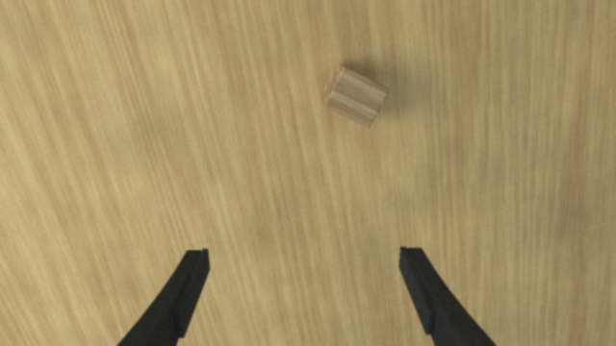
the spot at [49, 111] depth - 25 cm.
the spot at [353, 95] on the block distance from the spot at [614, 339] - 30 cm.
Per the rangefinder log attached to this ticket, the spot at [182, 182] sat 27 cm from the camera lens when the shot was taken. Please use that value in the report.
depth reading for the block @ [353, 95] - 22 cm.
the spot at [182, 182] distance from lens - 27 cm.
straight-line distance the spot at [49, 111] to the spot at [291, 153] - 15 cm.
